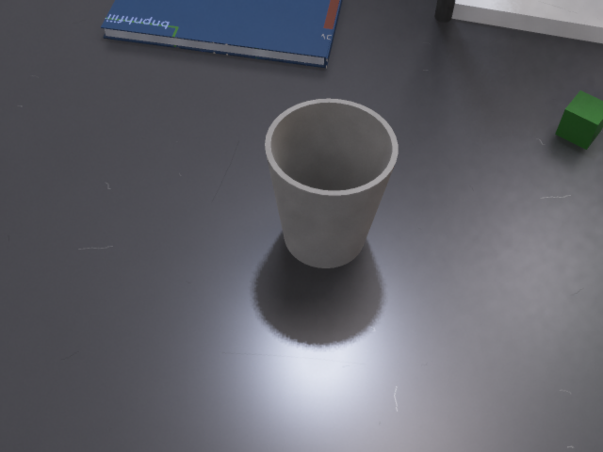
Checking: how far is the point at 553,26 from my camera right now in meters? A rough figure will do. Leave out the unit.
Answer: 0.57
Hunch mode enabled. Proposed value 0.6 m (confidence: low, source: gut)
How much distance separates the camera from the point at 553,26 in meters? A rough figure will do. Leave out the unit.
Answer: 0.57
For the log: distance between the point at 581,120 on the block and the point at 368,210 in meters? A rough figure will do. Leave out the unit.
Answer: 0.18
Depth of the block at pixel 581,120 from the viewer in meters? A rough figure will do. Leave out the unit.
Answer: 0.49
